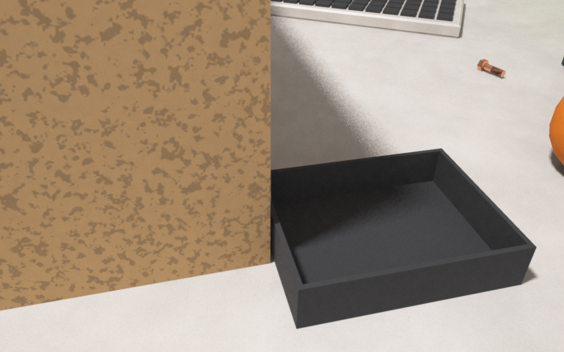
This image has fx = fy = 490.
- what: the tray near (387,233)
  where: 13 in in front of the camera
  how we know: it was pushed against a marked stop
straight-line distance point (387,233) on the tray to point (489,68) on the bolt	12.6 in
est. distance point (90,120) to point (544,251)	11.3 in
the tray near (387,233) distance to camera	13 in
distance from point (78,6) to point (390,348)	8.7 in
